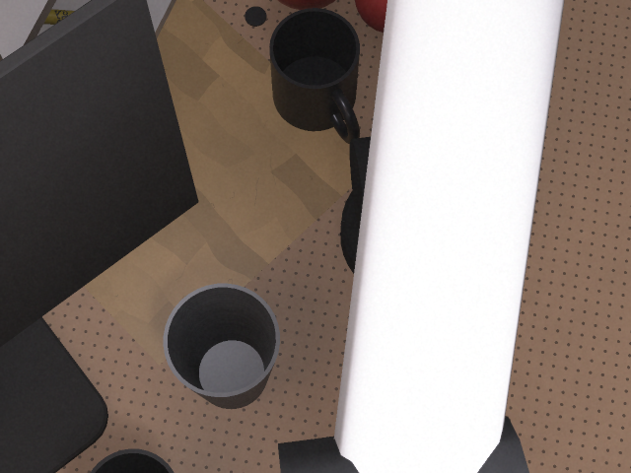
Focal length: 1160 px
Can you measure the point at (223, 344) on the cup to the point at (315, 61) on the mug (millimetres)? 265
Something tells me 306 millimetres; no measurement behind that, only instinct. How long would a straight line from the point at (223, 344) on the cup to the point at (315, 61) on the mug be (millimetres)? 265
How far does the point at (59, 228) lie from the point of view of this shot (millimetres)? 756
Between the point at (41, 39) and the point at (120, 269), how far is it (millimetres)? 402
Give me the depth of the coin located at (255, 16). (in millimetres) 1033
